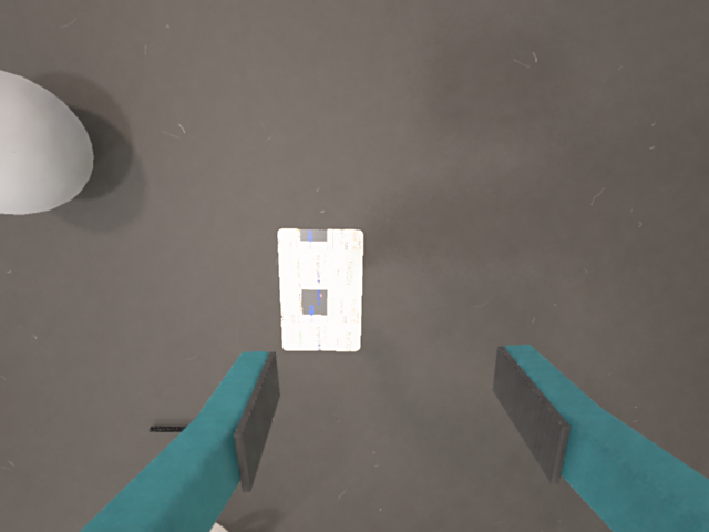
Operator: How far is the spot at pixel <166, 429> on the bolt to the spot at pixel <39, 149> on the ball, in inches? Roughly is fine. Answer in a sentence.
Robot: In the real scene, the spot at pixel <166, 429> on the bolt and the spot at pixel <39, 149> on the ball are separated by 8 inches, point to point.
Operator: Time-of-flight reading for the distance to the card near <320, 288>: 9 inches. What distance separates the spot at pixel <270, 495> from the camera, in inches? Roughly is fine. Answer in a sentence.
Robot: Relative to the camera, the spot at pixel <270, 495> sits at a depth of 11 inches.
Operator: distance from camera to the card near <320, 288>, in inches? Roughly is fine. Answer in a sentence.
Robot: The camera is separated from the card near <320, 288> by 9 inches.
